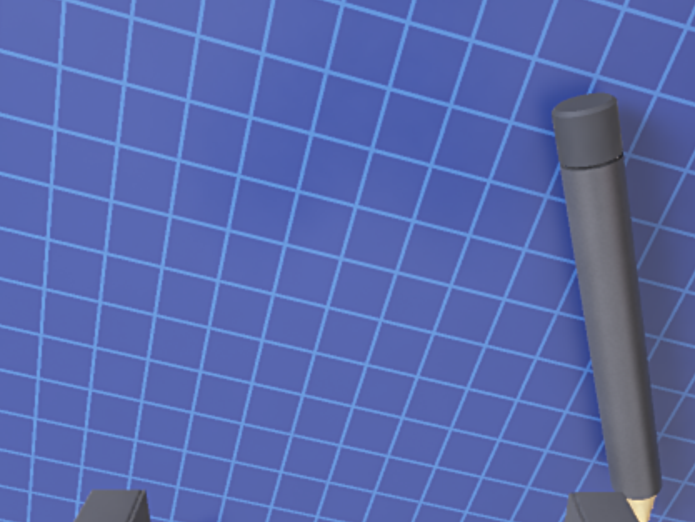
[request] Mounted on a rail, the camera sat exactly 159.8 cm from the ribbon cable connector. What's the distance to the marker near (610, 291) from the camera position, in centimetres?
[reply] Depth: 18.3 cm.
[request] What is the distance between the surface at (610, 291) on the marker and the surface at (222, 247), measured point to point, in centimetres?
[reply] ~10.7 cm
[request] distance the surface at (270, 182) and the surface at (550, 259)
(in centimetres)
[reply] They're about 8.1 cm apart.
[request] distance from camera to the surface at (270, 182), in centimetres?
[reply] 19 cm, roughly.
